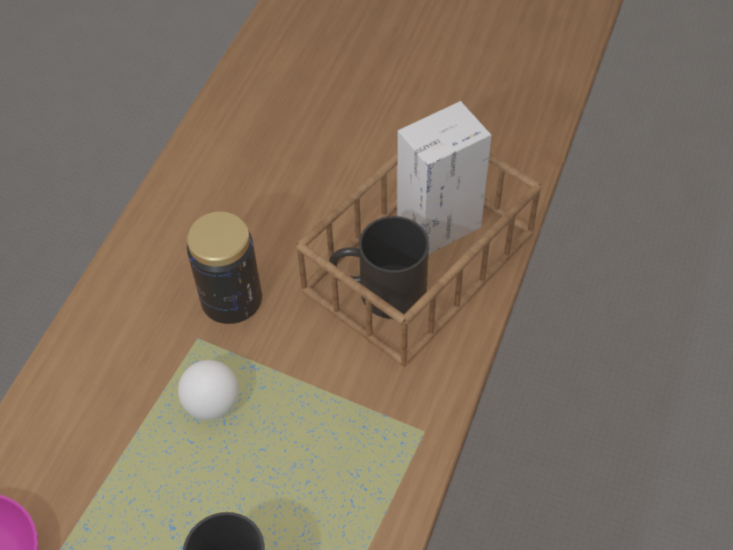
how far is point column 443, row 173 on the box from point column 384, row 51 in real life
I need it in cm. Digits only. 38.7
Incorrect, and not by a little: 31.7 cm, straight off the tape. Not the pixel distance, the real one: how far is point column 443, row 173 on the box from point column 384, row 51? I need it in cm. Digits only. 31.7
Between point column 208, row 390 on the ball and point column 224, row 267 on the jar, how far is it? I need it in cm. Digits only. 11.2
